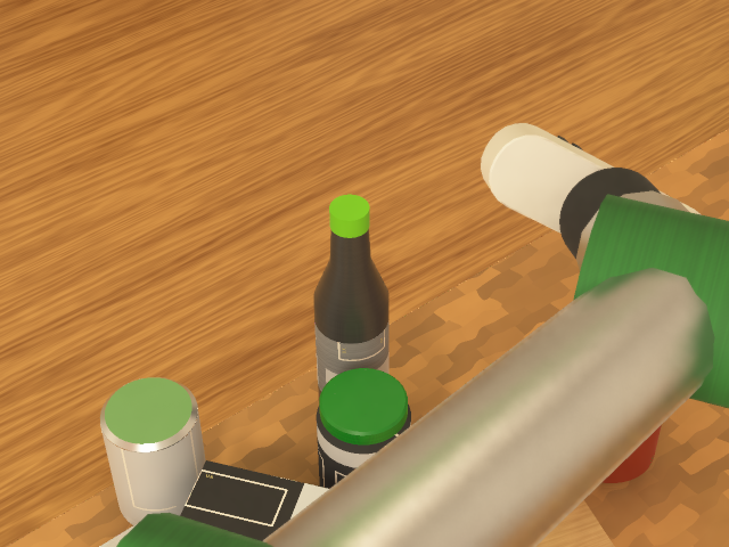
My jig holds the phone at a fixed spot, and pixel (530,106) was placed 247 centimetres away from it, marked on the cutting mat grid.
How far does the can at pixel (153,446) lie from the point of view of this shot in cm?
around 97 centimetres
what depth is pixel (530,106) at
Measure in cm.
247 centimetres
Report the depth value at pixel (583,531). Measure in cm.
around 105 centimetres
